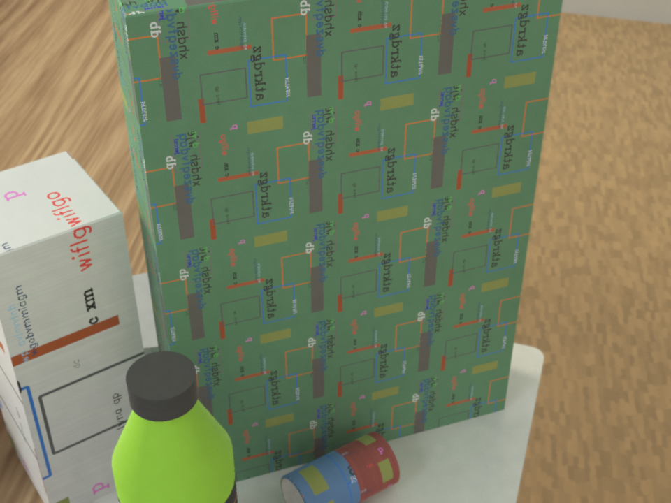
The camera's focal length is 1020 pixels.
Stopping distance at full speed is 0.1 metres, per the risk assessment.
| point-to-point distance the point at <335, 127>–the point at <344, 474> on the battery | 0.204 metres |
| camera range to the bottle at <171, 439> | 0.443 metres |
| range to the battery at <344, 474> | 0.574 metres |
